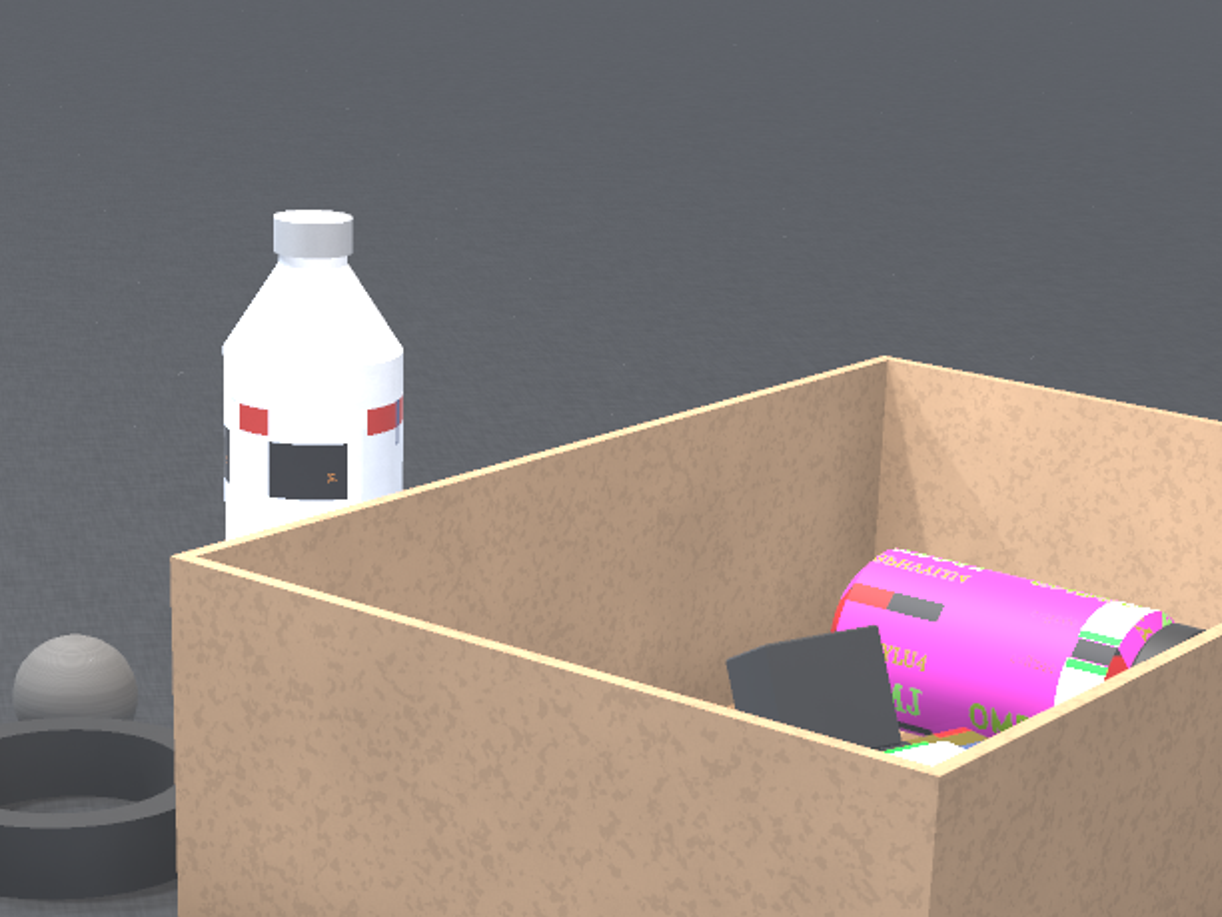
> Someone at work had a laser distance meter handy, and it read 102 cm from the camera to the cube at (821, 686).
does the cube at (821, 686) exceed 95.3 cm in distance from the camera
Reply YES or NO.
YES
